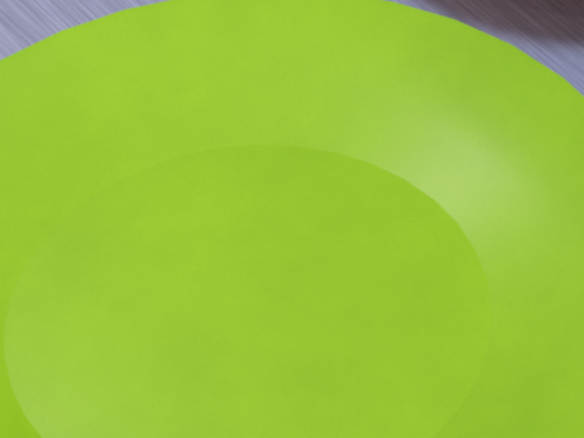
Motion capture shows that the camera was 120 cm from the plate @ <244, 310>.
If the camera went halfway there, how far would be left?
60 cm
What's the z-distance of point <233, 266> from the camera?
about 121.8 cm
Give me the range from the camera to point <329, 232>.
about 122.7 cm
